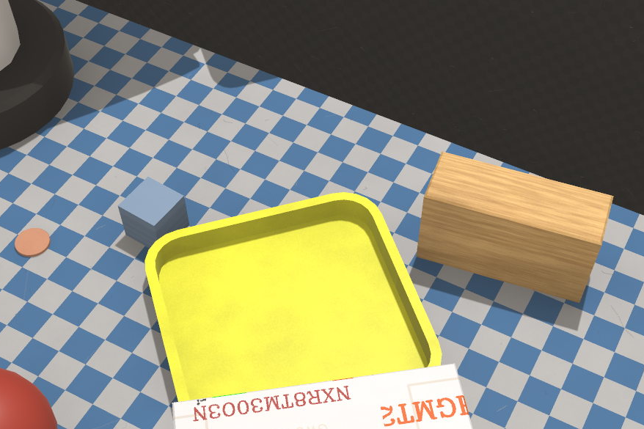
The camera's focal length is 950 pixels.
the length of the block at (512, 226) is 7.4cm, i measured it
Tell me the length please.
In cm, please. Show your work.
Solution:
Real size = 7.4 cm (given)
No estimate is needed, so the answer is 7.4 cm.
